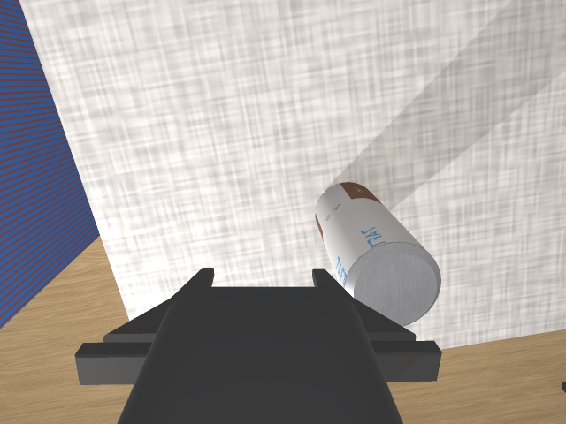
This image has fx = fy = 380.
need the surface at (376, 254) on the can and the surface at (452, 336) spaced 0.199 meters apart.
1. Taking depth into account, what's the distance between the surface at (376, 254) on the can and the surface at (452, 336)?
0.238 meters.
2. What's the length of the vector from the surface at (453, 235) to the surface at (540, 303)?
0.121 meters.
